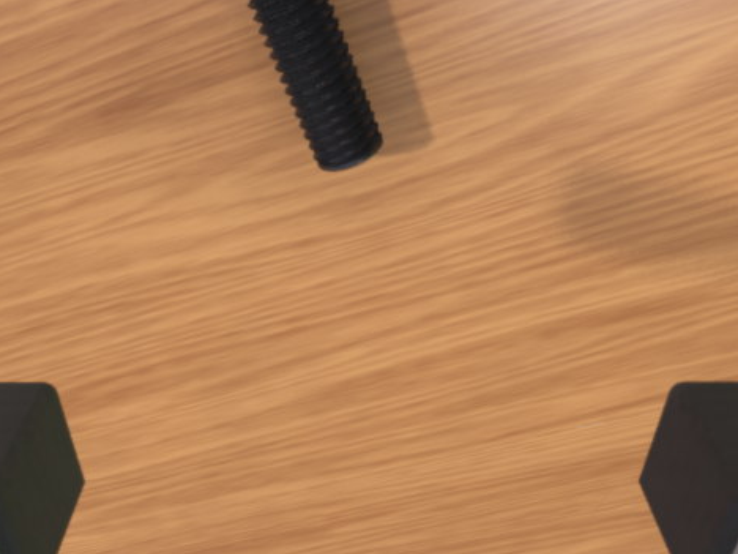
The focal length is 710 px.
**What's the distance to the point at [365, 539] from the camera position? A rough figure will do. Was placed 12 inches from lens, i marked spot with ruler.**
12 inches, going by the figure you gave.

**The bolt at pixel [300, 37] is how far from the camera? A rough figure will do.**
The camera is 7 inches from the bolt at pixel [300, 37].

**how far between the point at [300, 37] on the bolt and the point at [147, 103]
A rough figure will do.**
Straight line: 2 inches.

